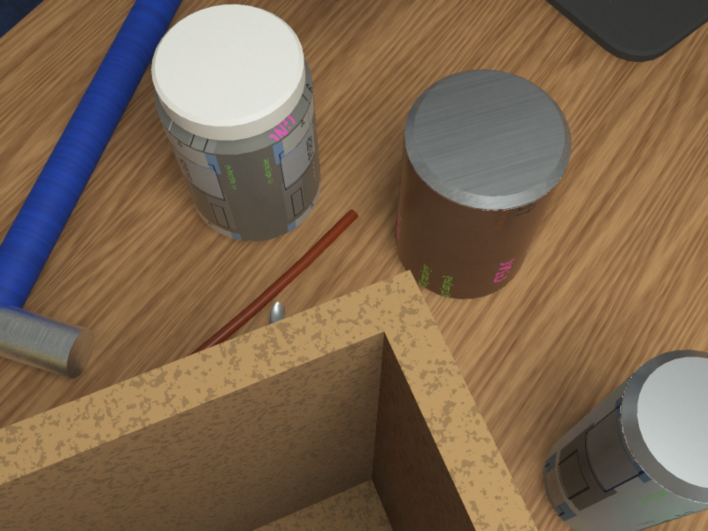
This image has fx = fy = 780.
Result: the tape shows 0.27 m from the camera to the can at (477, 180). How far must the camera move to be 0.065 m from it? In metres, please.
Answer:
0.205 m
